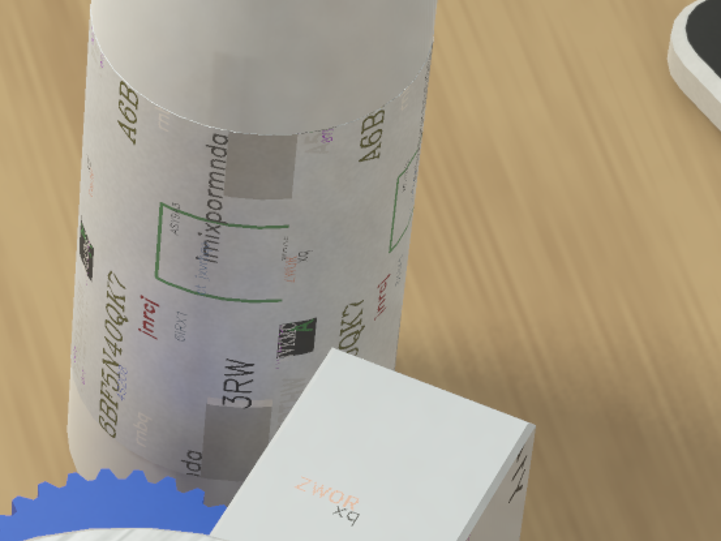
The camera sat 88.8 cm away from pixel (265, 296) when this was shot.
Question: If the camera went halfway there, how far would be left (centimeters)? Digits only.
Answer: 44.4

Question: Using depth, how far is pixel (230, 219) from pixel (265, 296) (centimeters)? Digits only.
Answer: 1.8

